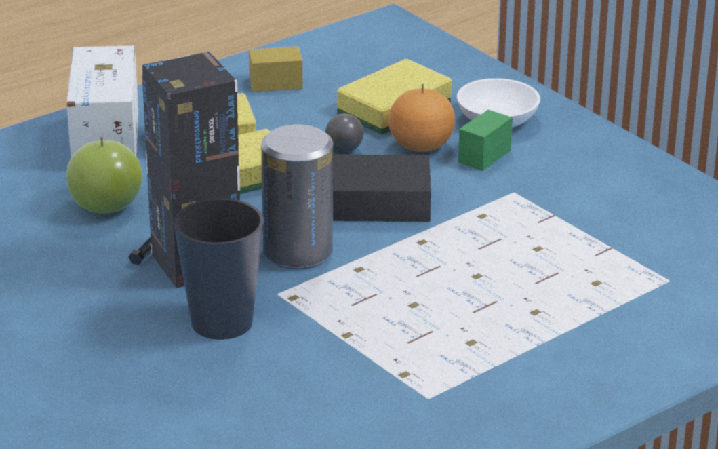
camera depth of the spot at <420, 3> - 4.34 metres.
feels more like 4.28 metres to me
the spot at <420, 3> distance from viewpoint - 4.34 metres.
